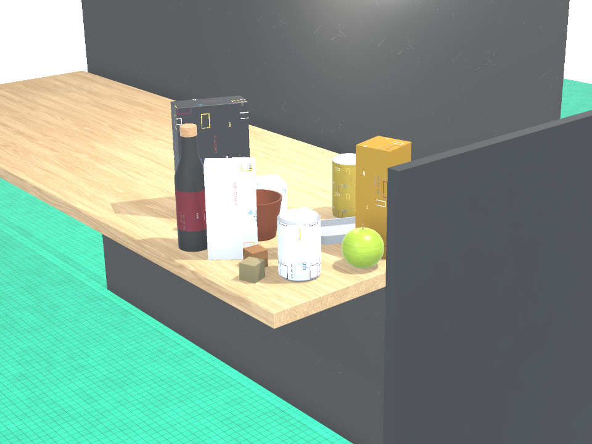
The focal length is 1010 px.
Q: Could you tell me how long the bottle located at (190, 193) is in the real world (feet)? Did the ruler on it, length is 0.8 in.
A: 0.8 in can't be right. It looks like about 0.8 ft.
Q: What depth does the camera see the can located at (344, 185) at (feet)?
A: The depth is 6.4 ft.
